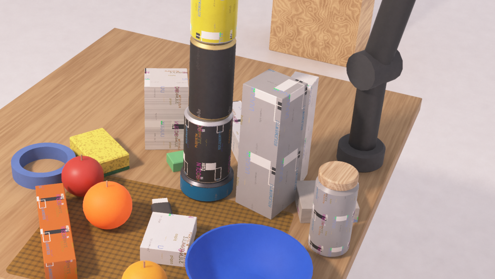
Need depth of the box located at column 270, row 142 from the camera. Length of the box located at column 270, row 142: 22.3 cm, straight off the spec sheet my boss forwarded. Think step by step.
Real span = 22.3 cm (from the question)
Edges: (260, 214), (276, 72)
Span in the image = √((276 - 260)² + (214 - 72)²) = 143 px
Focal length ≈ 790 px
Distance = focal length · real span / span in the image = 790 · 22.3 / 143 = 123.2 cm
